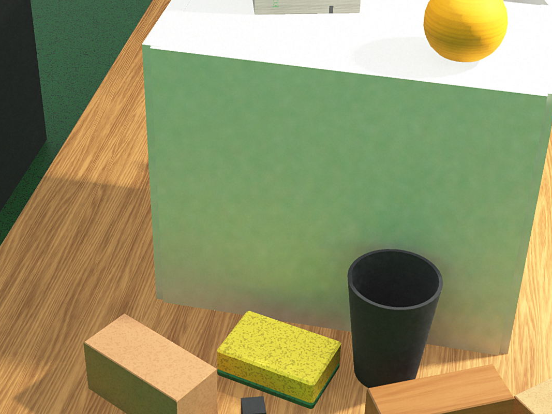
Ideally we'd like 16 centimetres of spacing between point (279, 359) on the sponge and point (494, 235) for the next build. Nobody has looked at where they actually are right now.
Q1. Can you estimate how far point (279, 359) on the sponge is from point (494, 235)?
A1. 20.4 centimetres.

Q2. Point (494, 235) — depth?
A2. 90.7 centimetres.

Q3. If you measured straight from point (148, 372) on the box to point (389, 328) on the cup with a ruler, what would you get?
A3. 19.3 centimetres.

